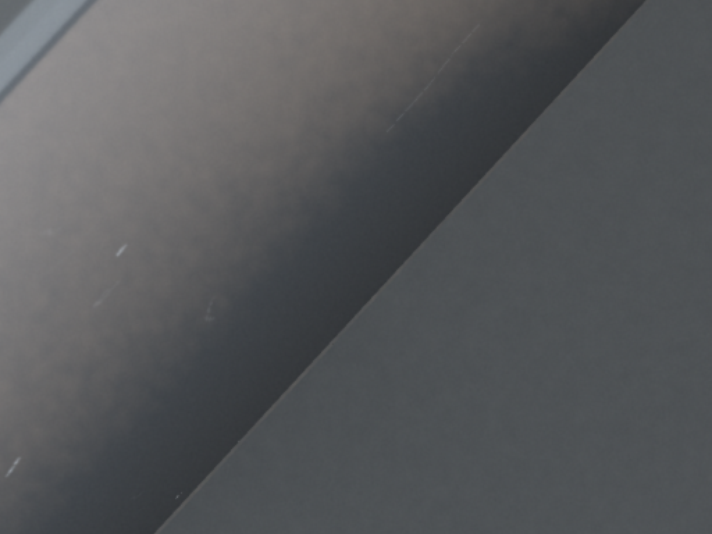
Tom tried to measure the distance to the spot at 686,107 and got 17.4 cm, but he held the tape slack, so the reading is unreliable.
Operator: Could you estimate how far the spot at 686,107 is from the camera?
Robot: It's about 75.4 cm away.
